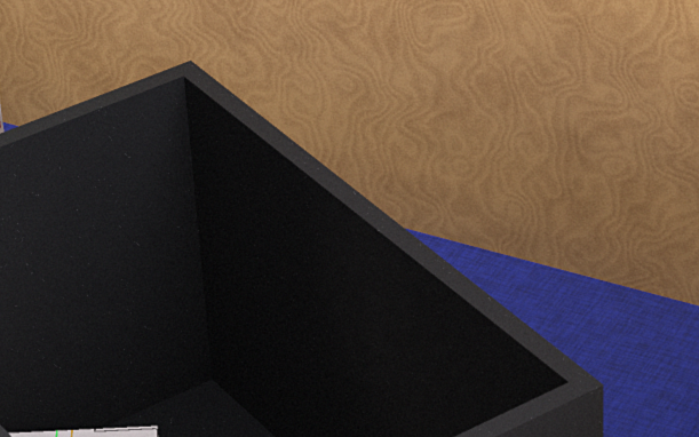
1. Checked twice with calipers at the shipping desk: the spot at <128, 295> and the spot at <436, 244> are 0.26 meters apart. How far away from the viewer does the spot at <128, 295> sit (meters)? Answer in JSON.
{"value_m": 1.73}
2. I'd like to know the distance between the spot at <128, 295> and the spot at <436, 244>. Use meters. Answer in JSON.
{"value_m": 0.26}
